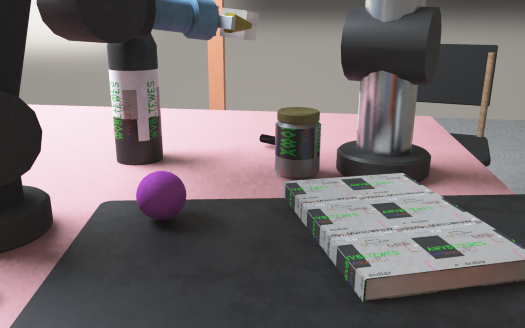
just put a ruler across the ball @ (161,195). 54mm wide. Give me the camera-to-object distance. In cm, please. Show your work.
Actual size ~ 5.4 cm (given)
Edge pixels: (143, 212), (178, 178)
Apparent size = sqrt((178 - 143)**2 + (212 - 178)**2) = 49 px
Focal length ~ 470 px
Depth = focal length * actual size / apparent size = 470 * 5.4 / 49 = 51.8 cm
